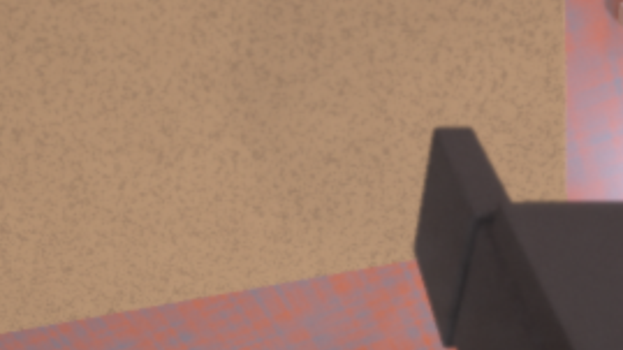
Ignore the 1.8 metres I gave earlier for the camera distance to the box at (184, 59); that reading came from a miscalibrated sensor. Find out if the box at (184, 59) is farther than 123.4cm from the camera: no
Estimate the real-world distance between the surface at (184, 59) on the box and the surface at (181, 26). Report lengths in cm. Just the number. 0.7
